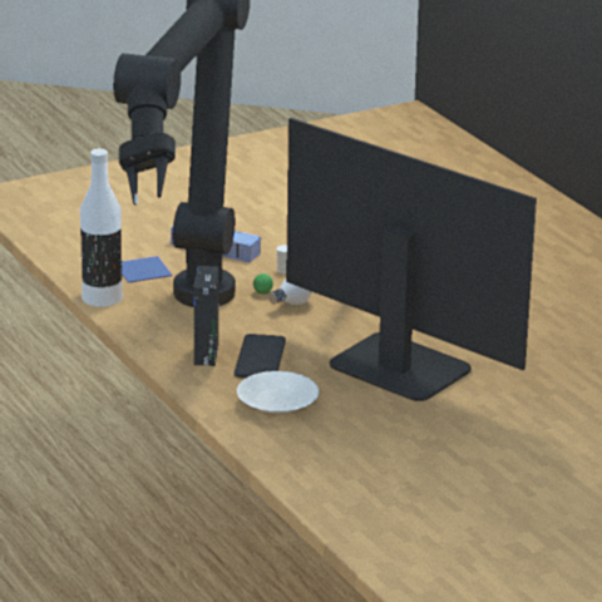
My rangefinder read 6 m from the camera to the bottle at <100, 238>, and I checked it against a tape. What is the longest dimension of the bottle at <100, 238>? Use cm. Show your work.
Depth ≈ 600.0 cm (from the question)
Opposite edges: (99, 149), (102, 305)
Span in the image = √((102 - 99)² + (305 - 149)²) = 156 px
Focal length ≈ 2390 px
Physical span = depth × span in the image / focal length = 600.0 × 156 / 2390 = 39.2 cm
